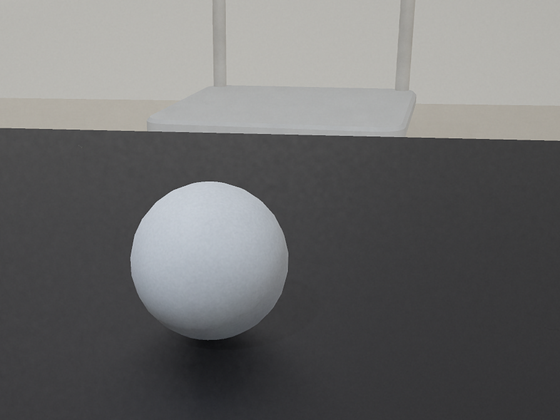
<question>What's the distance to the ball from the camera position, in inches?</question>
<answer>Roughly 7.6 inches</answer>
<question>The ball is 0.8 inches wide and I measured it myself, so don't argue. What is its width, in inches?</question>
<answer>0.8 inches</answer>
